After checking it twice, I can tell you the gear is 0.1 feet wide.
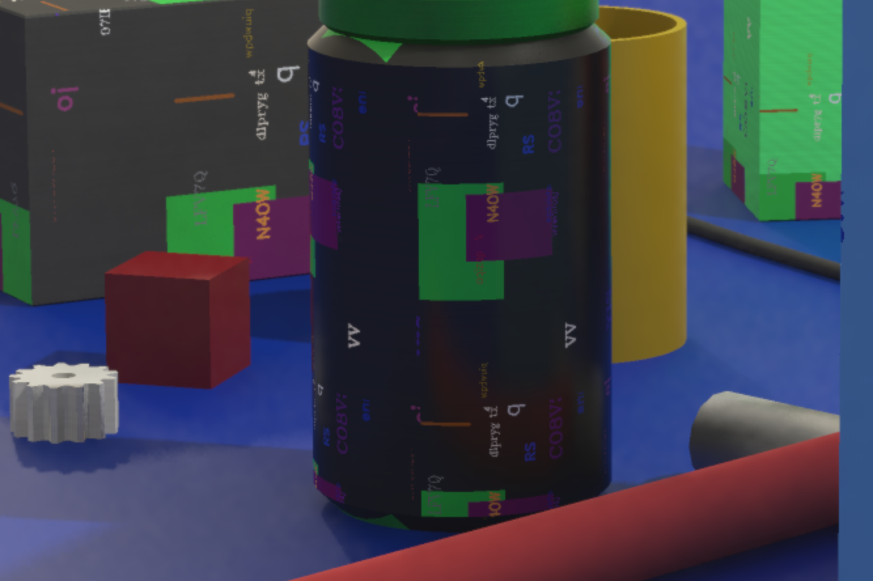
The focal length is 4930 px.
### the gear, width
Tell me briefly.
The true width of the gear is 0.1 feet.

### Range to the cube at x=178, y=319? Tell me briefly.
The camera depth at the cube at x=178, y=319 is 4.9 feet.

